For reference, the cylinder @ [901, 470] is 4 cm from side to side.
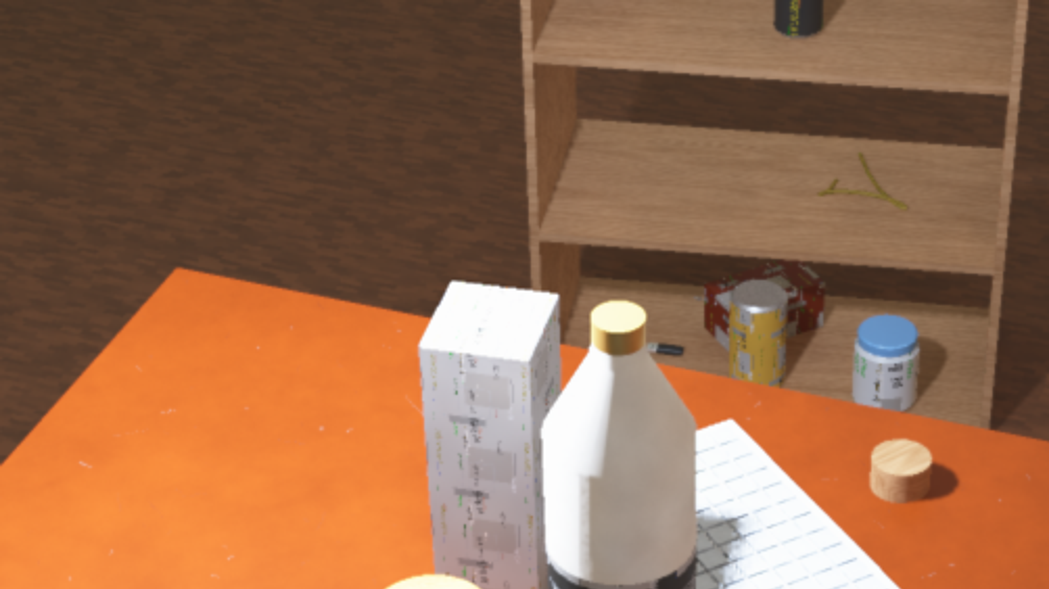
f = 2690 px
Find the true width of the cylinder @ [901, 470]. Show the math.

Physical span ≈ 4.0 cm (your figure)
No estimate is needed, so the answer is 4.0 cm.
